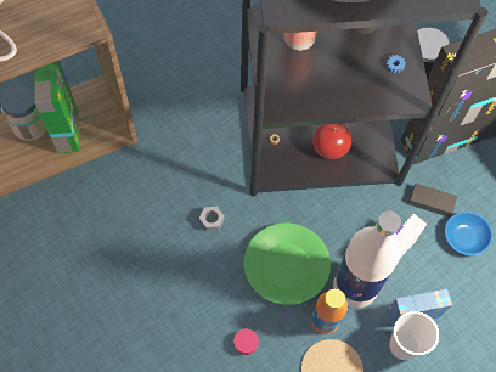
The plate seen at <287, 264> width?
15 cm
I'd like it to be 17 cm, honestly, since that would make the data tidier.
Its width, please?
15 cm
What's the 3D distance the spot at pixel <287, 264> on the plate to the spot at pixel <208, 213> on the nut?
17 cm
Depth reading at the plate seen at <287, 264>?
130 cm
